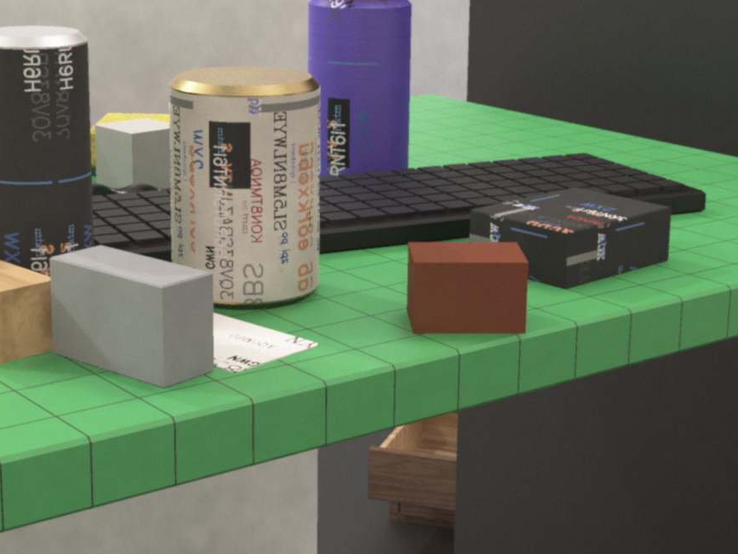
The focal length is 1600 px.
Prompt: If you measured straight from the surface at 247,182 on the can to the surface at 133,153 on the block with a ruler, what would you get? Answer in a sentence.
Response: A straight line from the surface at 247,182 on the can to the surface at 133,153 on the block would be 27.1 cm long.

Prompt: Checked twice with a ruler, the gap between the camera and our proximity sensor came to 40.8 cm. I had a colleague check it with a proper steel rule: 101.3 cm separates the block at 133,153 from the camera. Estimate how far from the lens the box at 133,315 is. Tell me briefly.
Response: The box at 133,315 sits 67.2 cm from the camera.

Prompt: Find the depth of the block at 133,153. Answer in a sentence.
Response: The camera sees the block at 133,153 at a depth of 101.3 cm.

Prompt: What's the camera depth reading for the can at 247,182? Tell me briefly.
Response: The scene depth at the can at 247,182 is 76 cm.

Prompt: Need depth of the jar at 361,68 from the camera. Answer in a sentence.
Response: Relative to the camera, the jar at 361,68 sits at a depth of 102.6 cm.

